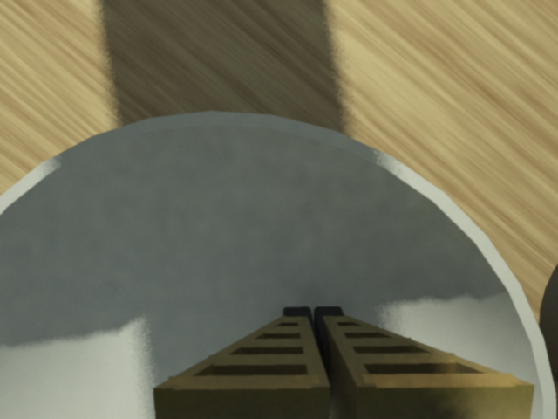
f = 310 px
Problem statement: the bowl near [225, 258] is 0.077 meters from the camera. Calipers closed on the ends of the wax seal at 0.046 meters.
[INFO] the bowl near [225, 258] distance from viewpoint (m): 0.077
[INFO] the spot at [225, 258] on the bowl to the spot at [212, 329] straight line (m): 0.019
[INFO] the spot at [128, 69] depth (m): 0.077
